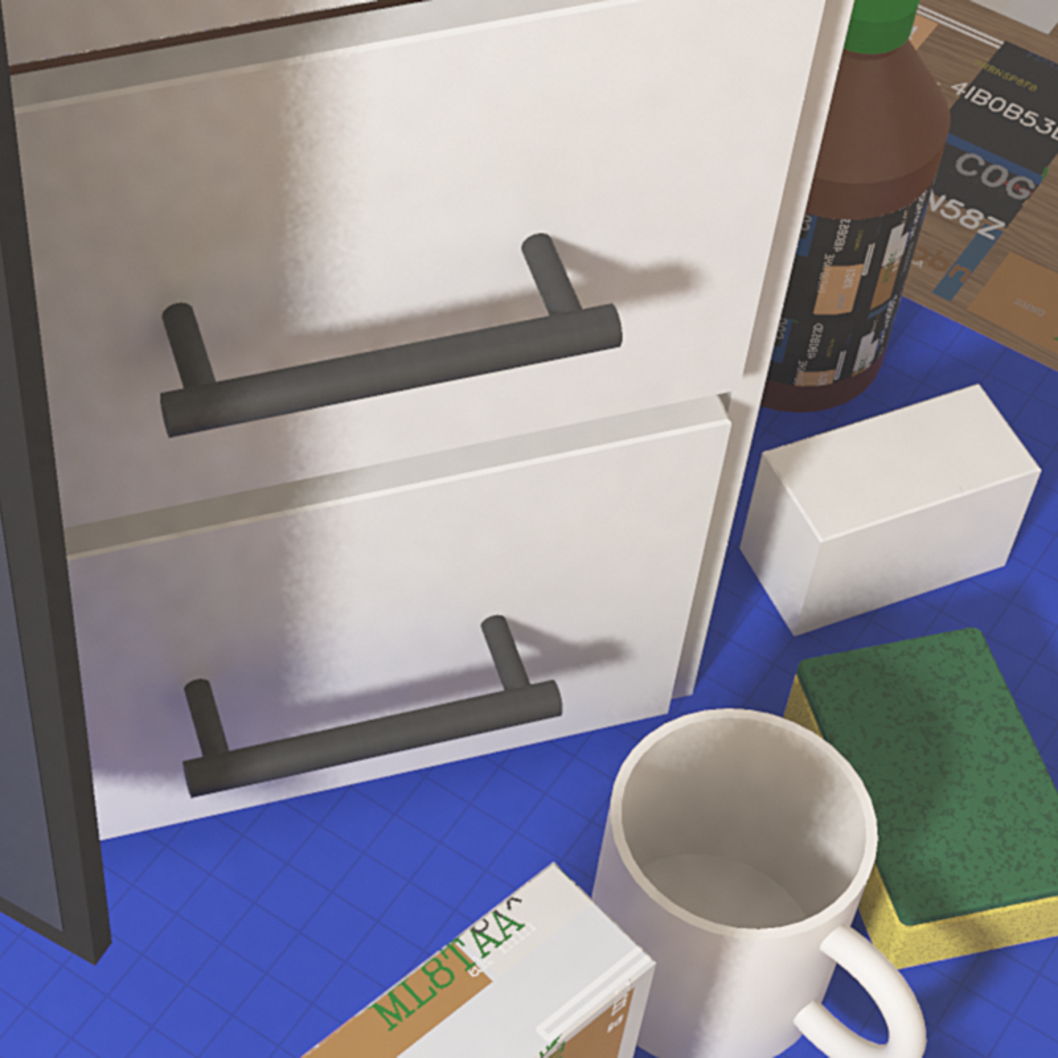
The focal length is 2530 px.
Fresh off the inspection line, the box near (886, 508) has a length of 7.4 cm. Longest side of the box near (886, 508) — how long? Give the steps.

Actual size ≈ 7.4 cm, as given
So the length is 7.4 cm.
